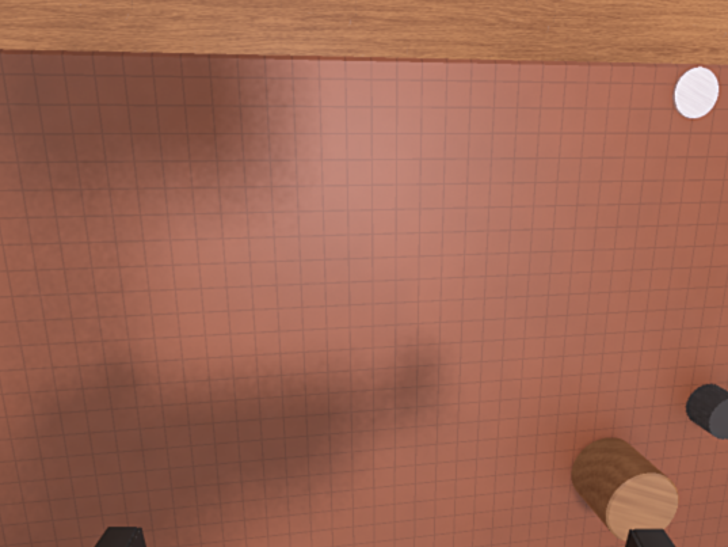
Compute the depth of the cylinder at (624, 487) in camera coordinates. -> about 10 in
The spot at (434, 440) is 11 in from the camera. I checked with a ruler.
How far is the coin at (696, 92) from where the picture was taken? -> about 10 in
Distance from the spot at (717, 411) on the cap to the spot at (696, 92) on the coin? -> about 6 in
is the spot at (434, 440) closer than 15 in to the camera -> yes
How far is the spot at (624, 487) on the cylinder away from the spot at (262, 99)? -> about 10 in
